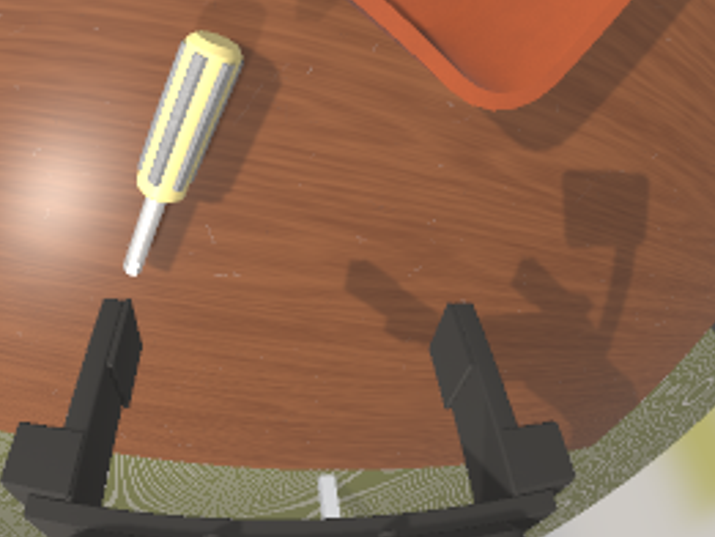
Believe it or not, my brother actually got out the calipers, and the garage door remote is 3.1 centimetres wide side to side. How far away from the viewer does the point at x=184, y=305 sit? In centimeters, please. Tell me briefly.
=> About 26.7 centimetres.
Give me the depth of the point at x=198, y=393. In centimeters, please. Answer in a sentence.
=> It's 32.9 centimetres away.
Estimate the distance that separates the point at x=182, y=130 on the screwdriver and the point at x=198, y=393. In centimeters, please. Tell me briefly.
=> Estimated: 22.1 centimetres.
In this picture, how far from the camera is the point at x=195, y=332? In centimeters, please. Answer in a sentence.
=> I'd estimate 28.5 centimetres.
